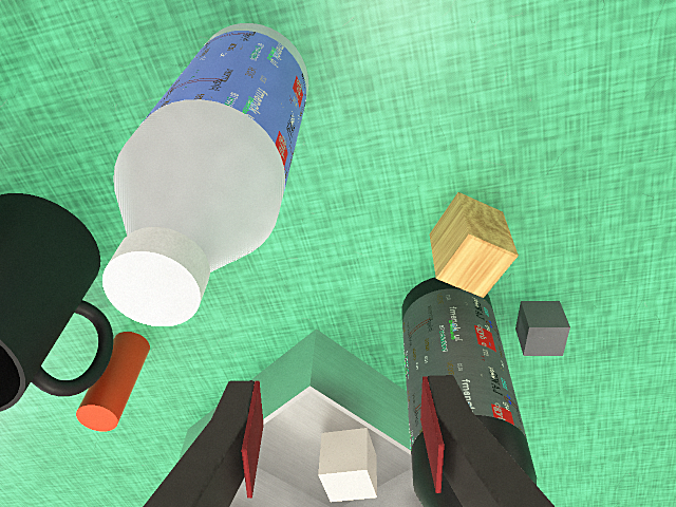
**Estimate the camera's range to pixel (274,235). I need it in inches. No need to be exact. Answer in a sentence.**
Seen from the camera, pixel (274,235) lies at a depth of 15 in.

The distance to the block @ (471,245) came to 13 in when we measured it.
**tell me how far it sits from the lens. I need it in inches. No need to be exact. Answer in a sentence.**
The block @ (471,245) has a depth from the camera of 13 in.

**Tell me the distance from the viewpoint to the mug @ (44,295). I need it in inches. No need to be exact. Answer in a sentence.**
Seen from the camera, the mug @ (44,295) lies at a depth of 14 in.

